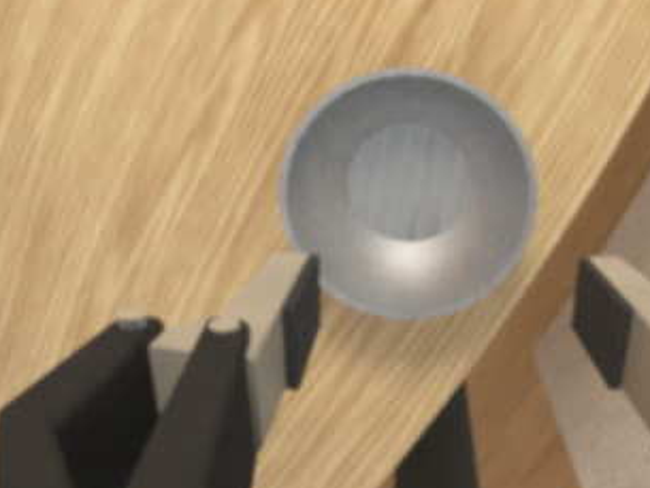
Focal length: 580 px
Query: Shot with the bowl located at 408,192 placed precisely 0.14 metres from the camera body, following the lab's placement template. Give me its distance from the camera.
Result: No need to estimate: it's 0.14 metres.
